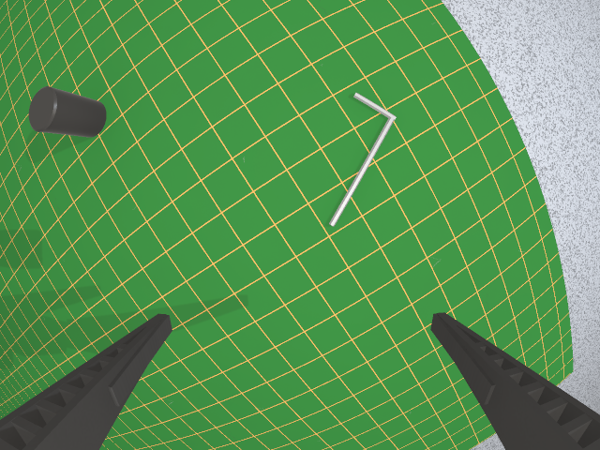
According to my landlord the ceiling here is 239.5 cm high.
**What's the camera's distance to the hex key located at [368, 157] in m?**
0.152 m

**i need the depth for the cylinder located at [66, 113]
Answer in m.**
0.112 m

